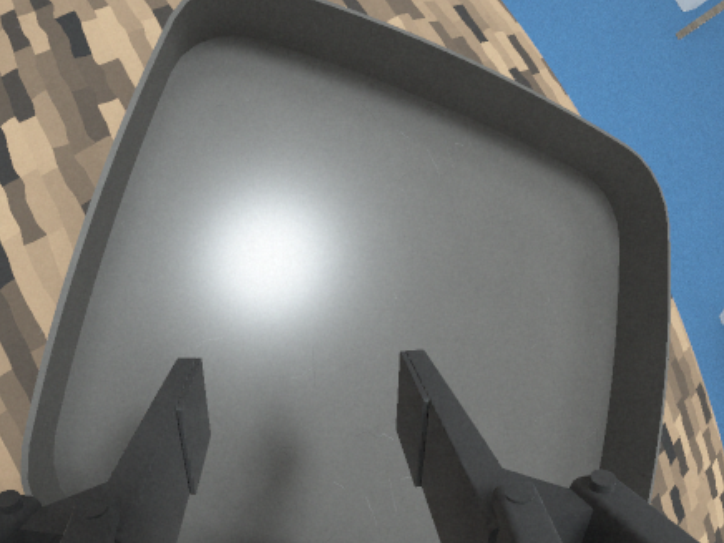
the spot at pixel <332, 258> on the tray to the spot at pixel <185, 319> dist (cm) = 7
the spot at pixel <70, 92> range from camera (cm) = 19
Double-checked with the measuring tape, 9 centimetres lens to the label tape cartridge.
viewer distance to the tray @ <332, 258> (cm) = 21
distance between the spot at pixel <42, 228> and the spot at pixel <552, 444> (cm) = 25
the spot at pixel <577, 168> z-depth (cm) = 28
